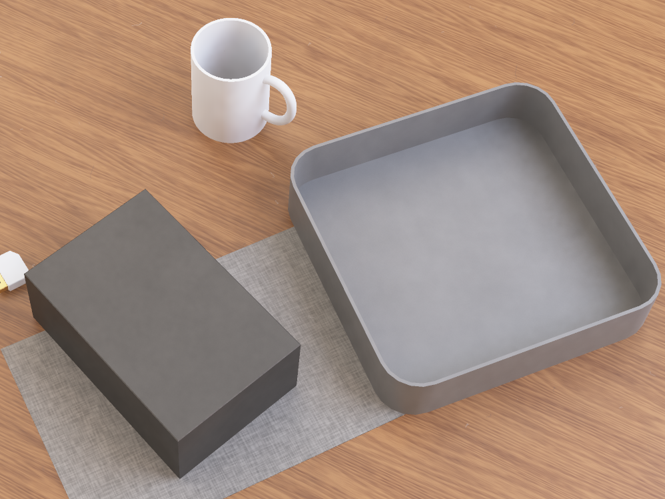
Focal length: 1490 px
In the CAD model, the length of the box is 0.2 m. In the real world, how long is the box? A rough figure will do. You said it's 0.2 m.
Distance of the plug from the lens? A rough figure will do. That's 1.2 m.
